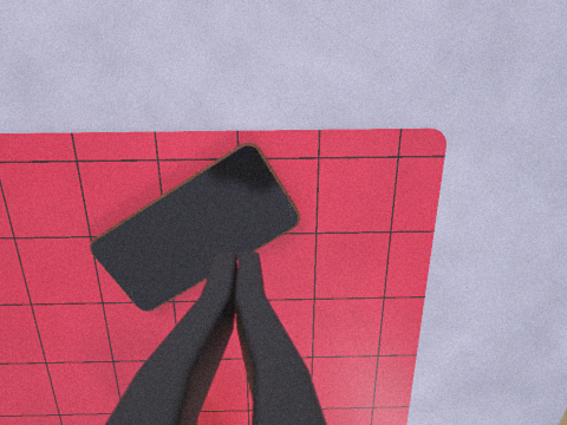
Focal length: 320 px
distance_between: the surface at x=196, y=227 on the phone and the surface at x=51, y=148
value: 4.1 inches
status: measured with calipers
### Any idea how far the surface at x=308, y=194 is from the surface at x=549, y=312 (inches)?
It comes to 8.3 inches.

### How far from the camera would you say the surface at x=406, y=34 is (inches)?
That's 7.6 inches.

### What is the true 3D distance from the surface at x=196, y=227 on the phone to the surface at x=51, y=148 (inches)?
Using the given value, 4.1 inches.

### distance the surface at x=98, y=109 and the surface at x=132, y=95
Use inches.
Straight line: 0.9 inches.

